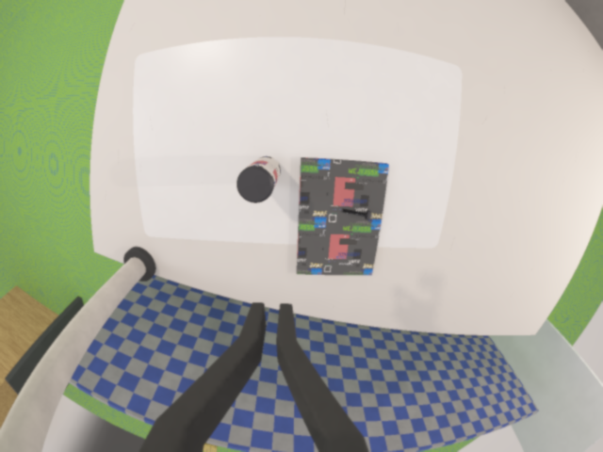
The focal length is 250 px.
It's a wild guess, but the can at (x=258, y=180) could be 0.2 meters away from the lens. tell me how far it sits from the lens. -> 0.336 meters from the camera.
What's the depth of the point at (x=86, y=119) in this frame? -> The camera is 0.921 meters from the point at (x=86, y=119).
